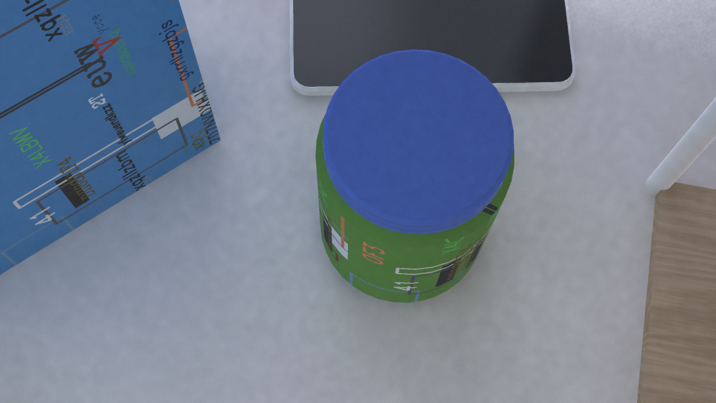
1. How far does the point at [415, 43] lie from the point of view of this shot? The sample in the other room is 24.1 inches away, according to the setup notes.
Along the camera's viewing axis, the point at [415, 43] is 19.9 inches out.
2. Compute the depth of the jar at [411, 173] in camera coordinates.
The jar at [411, 173] has a depth from the camera of 14.4 inches.
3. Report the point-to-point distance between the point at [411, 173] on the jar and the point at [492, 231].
The direct distance between the point at [411, 173] on the jar and the point at [492, 231] works out to 5 inches.
